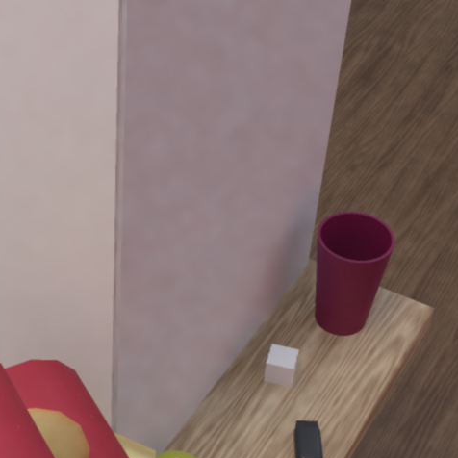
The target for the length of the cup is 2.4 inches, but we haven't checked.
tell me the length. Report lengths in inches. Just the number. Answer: 5
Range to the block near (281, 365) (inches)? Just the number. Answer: 49.5
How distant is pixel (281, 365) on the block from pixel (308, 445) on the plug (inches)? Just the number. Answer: 3.8
